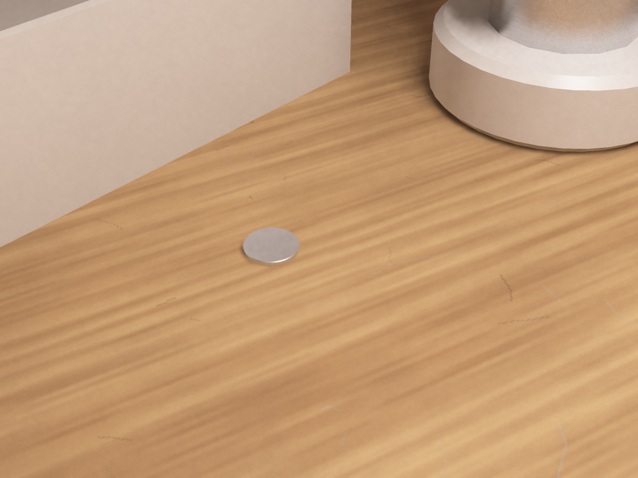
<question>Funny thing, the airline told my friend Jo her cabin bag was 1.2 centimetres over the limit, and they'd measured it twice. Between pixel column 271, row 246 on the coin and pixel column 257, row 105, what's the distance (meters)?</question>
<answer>Just about 0.096 m.</answer>
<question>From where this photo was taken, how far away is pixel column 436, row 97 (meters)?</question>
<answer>0.398 m or so.</answer>
